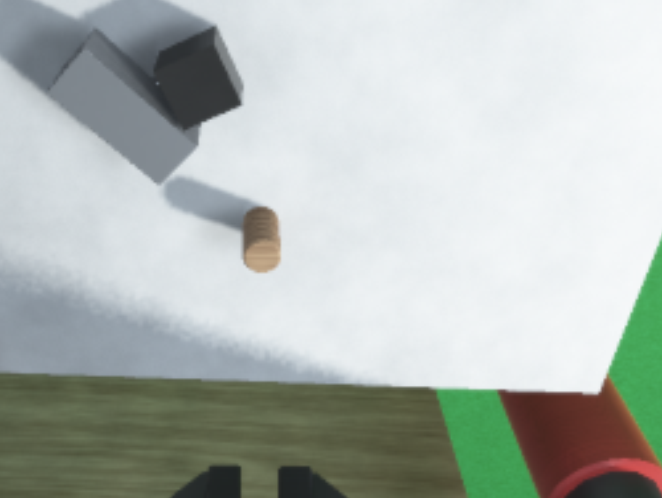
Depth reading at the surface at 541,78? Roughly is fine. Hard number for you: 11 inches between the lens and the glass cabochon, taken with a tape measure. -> 17 inches.
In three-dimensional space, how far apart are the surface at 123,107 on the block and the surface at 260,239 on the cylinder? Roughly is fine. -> 4 inches.
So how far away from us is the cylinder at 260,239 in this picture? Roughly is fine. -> 16 inches.
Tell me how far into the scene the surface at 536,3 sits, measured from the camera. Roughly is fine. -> 16 inches.
